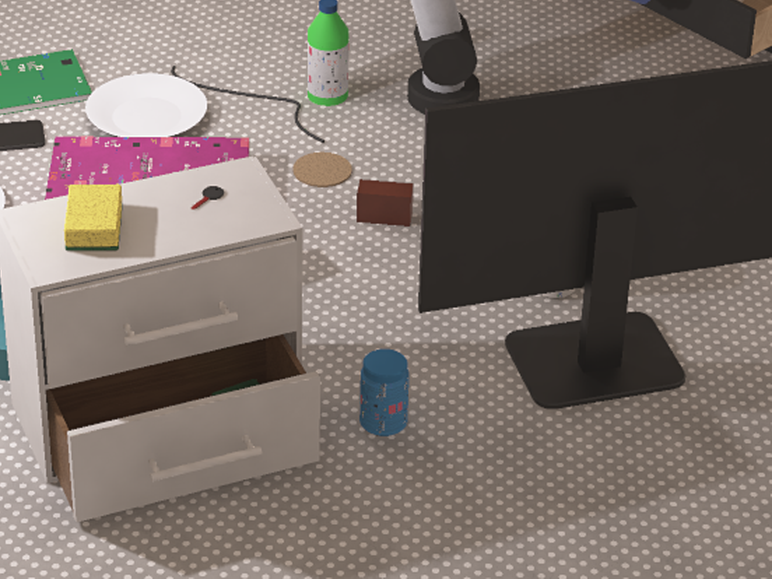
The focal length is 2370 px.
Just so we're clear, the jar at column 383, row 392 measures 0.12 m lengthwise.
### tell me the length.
0.12 m

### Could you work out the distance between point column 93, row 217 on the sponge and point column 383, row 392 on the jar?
about 0.47 m

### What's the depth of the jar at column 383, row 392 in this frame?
about 3.19 m

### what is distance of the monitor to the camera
about 3.19 m

